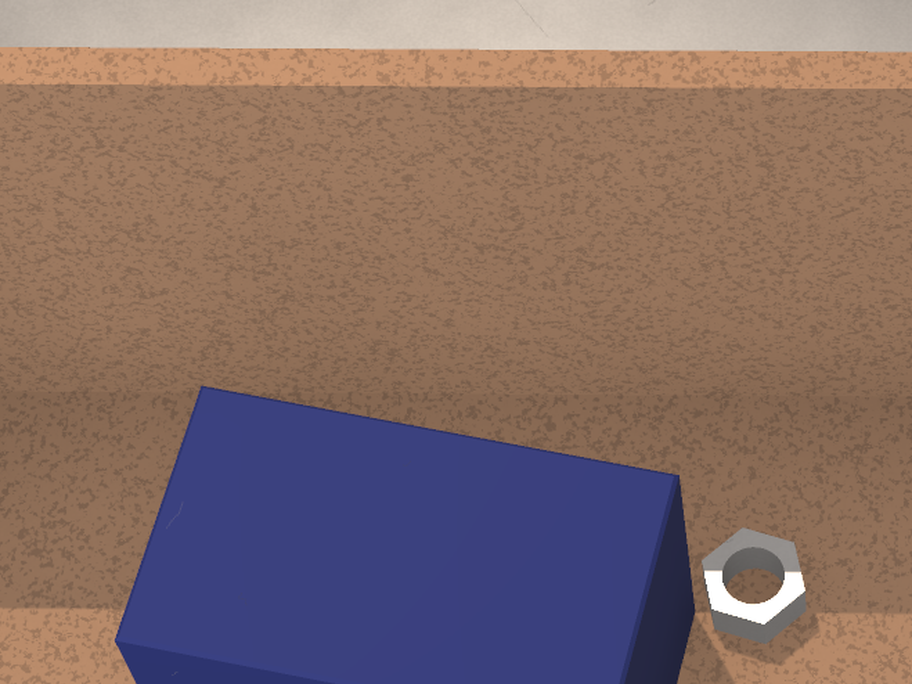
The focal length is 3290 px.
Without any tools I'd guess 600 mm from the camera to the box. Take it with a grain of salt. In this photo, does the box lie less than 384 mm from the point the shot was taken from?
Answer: no
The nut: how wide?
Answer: 19 mm
